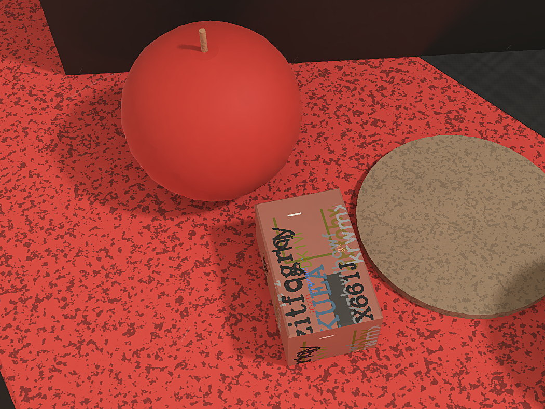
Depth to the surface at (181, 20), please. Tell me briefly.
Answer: The camera is 34.8 centimetres from the surface at (181, 20).
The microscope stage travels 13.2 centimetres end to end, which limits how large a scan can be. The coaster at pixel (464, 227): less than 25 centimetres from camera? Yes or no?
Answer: No
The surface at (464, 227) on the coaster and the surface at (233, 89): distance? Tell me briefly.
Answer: Just about 11.8 centimetres.
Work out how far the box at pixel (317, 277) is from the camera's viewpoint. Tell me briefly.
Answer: Depth: 27.2 centimetres.
